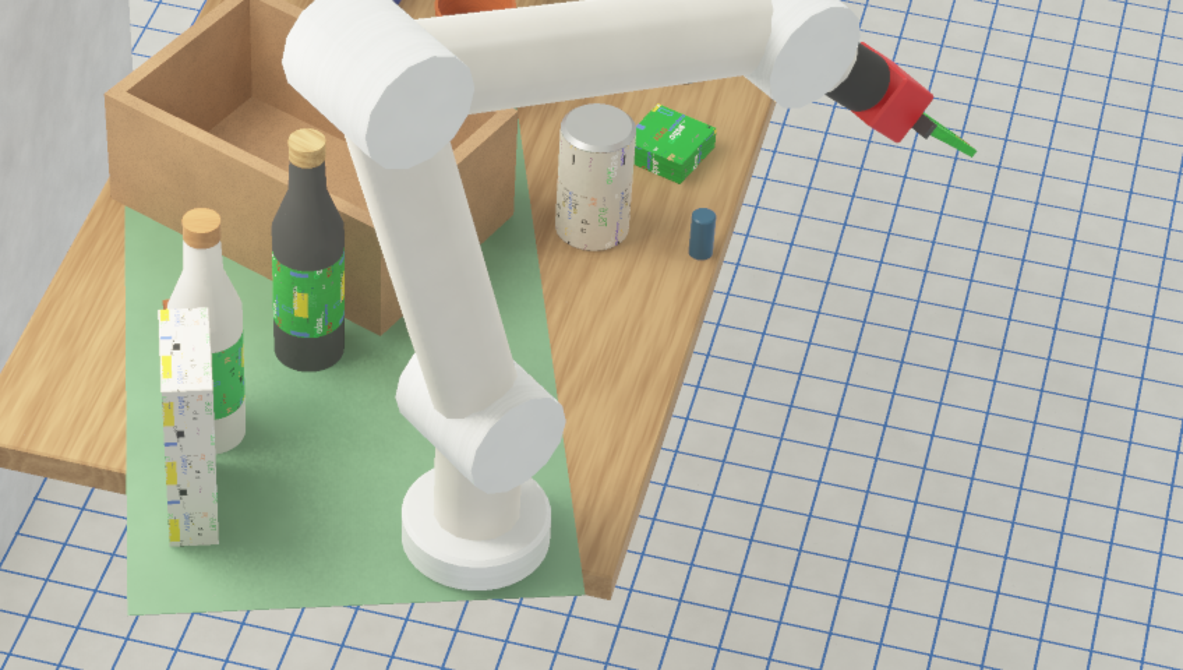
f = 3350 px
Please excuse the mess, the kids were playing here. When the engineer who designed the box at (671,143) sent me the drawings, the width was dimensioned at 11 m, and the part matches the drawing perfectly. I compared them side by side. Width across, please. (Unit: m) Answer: 11 m can't be right. It looks like about 0.07 m.
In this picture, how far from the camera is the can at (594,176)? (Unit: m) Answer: 2.92 m
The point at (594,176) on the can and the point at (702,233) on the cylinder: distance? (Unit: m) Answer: 0.11 m
